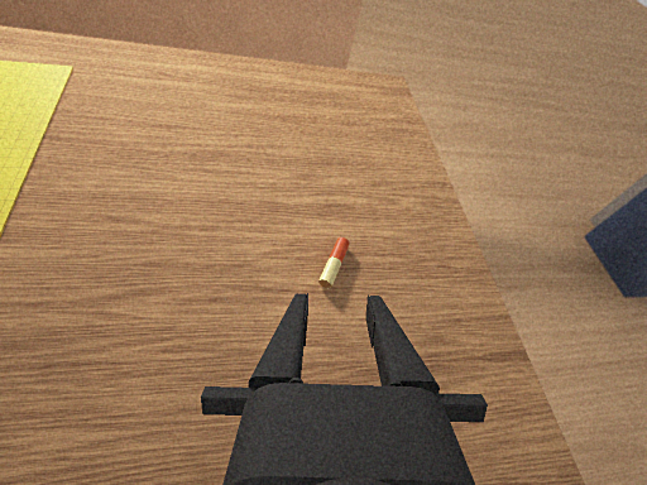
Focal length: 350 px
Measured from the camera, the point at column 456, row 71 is 198.7 cm away.
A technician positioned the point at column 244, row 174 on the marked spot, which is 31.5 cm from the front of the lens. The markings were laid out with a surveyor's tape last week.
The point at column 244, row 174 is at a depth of 31.5 cm.
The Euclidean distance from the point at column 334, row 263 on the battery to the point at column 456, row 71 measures 212.1 cm.
